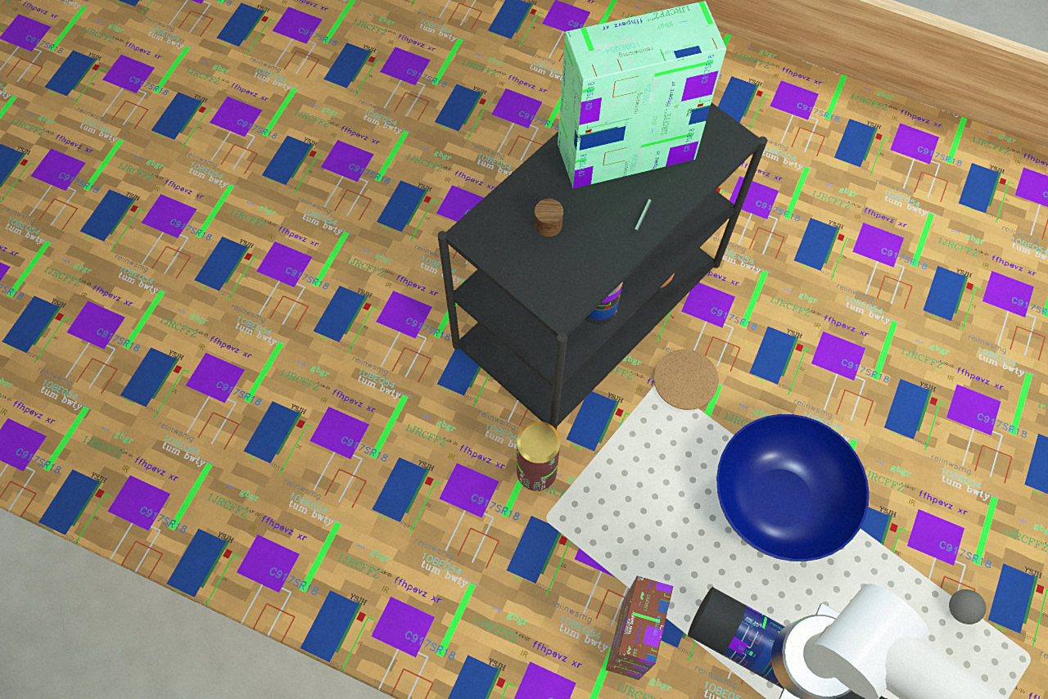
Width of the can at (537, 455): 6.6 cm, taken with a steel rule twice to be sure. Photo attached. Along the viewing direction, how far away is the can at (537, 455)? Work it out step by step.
Physical size ~ 6.6 cm (as stated)
Endpoints: (517, 456), (558, 456)
Size in pixels = 558 - 517 = 41 px
Focal length ~ 1050 px
Distance = focal length * physical size / size in pixels = 1050 * 6.6 / 41 = 169.0 cm
